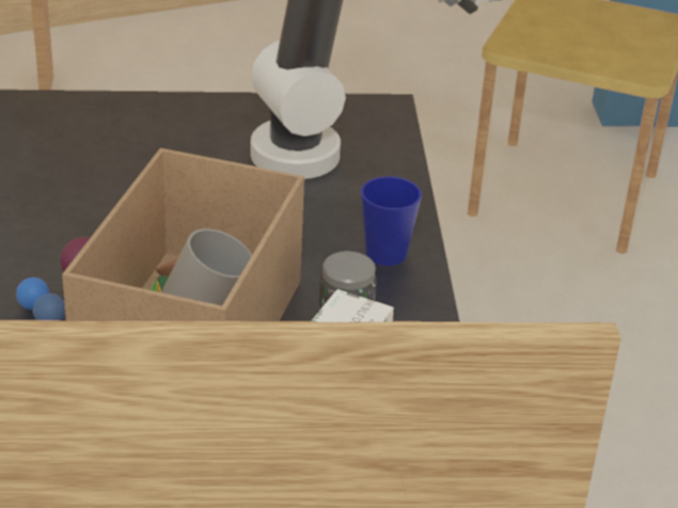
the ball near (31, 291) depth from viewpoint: 177.9 centimetres
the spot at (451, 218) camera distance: 348.2 centimetres
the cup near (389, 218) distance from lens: 186.7 centimetres
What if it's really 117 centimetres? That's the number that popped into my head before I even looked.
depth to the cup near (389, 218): 186.7 centimetres
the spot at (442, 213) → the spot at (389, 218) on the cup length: 164.1 centimetres
